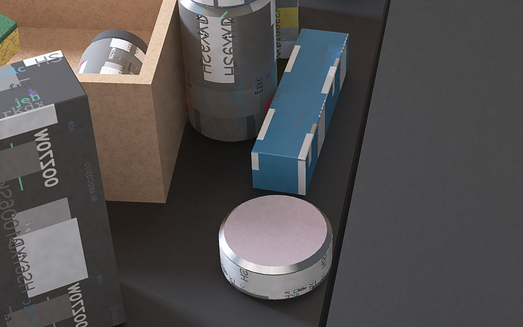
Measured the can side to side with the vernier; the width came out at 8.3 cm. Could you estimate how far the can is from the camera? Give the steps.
Real span = 8.3 cm (your figure)
Edge pixels: (219, 247), (331, 247)
Apparent span = 331 - 219 = 112 px
Focal length ~ 1060 px
Distance from the camera = focal length * real span / apparent span = 1060 * 8.3 / 112 = 78.6 cm
